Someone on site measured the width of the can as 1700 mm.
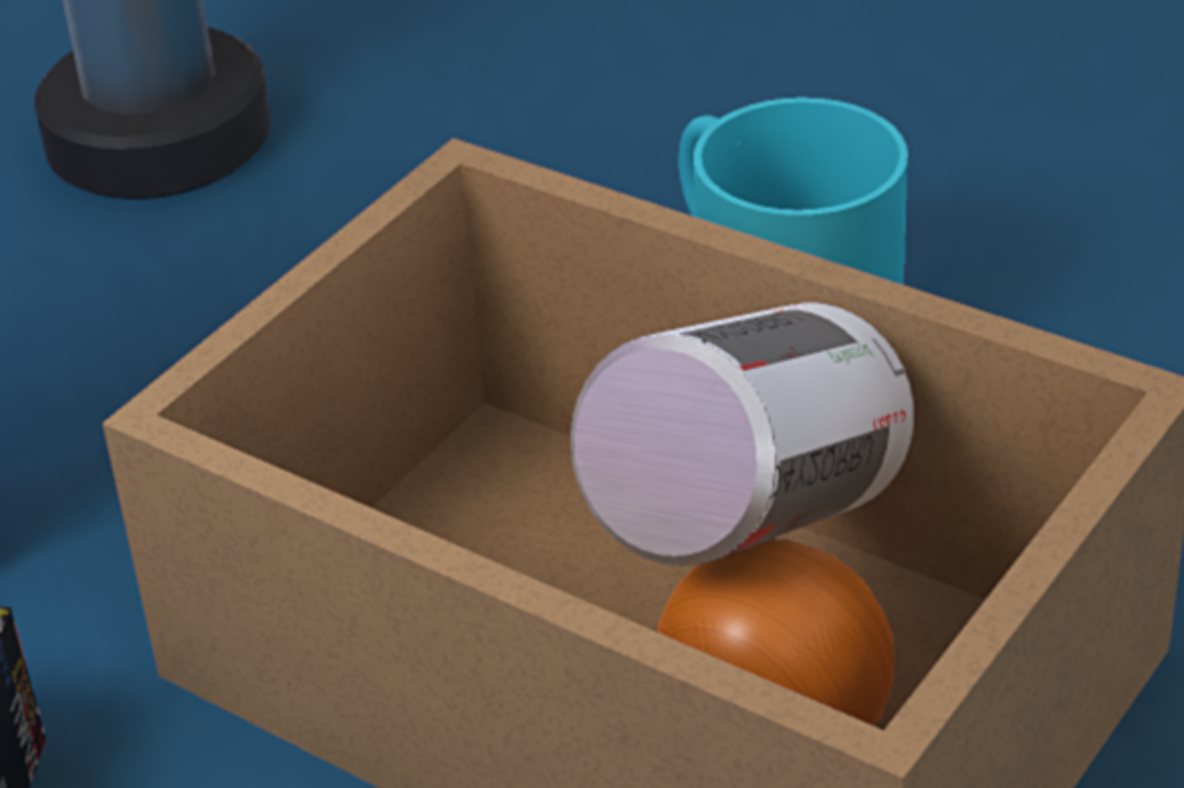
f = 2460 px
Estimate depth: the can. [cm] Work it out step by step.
1700 mm can't be right, so I'll go by the picture.
Physical span ≈ 7.0 cm
Endpoints: (707, 324), (777, 534)
Span in the image = √((777 − 707)² + (534 − 324)²) = 221 px
Depth = focal length × physical span / span in the image = 2460 × 7.0 / 221 = 77.9 cm
